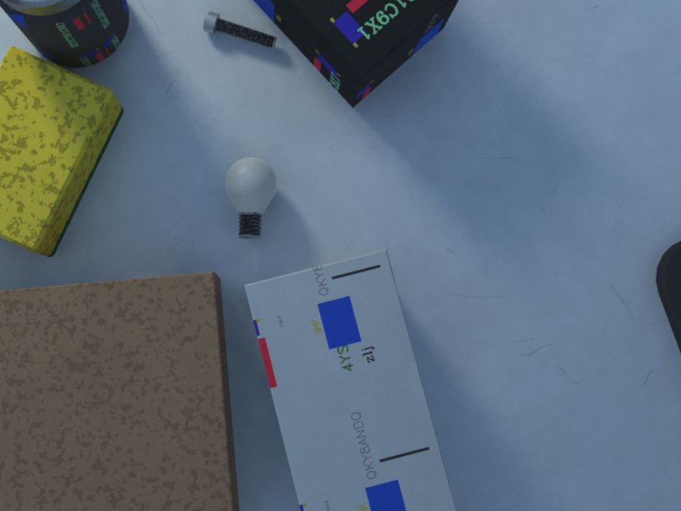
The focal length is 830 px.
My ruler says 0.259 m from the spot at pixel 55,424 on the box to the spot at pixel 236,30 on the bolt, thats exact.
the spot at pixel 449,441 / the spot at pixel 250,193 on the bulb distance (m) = 0.191
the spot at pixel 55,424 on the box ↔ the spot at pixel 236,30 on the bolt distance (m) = 0.259
